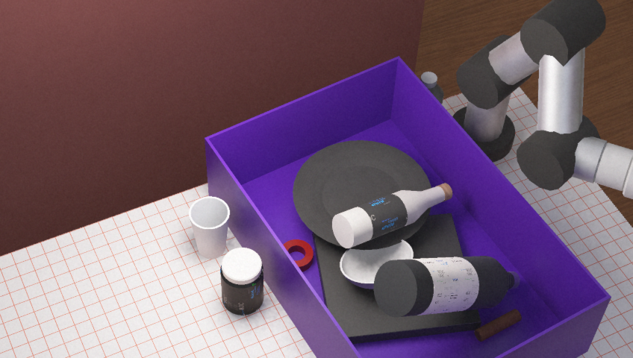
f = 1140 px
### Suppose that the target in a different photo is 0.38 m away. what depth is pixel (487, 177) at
1.96 m

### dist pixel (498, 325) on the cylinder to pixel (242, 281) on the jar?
0.44 m

